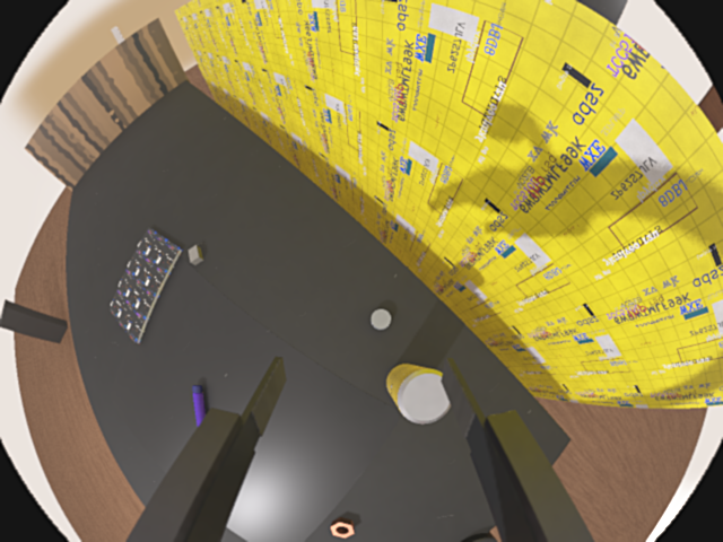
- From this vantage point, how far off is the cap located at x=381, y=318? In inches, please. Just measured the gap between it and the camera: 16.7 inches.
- 16.7 inches
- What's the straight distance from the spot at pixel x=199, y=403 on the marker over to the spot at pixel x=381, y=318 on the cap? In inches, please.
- Approximately 15.9 inches
